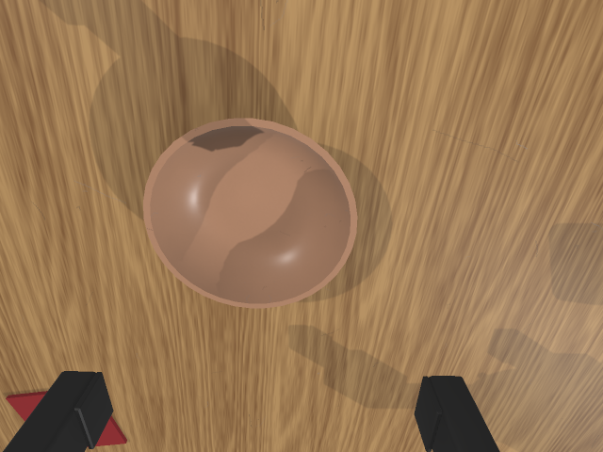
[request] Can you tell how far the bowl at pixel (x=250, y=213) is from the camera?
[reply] About 18.4 cm.
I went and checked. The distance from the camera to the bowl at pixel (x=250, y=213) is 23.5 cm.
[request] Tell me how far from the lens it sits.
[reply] 23.5 cm.
